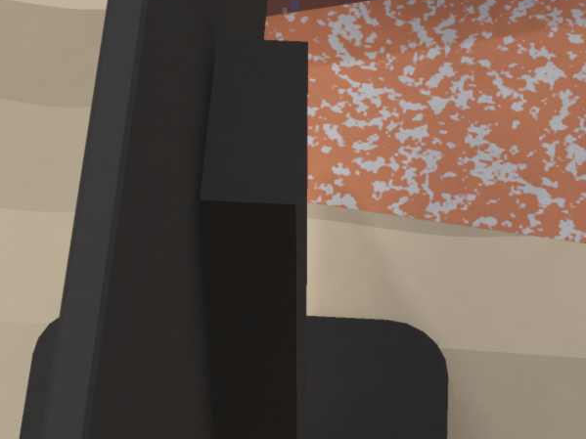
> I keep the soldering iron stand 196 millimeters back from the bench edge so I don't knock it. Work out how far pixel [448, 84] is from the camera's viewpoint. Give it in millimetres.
882 millimeters.
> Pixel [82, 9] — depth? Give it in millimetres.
909 millimeters.
